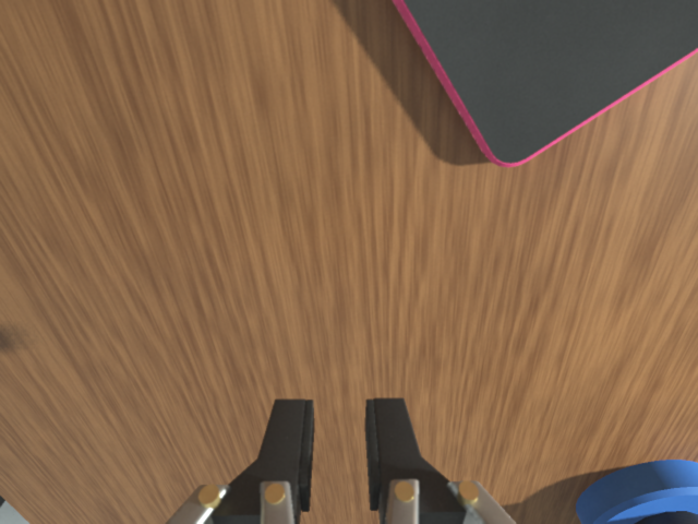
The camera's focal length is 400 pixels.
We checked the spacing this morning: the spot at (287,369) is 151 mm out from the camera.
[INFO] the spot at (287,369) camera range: 151 mm
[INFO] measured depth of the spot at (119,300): 132 mm
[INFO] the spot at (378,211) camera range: 116 mm
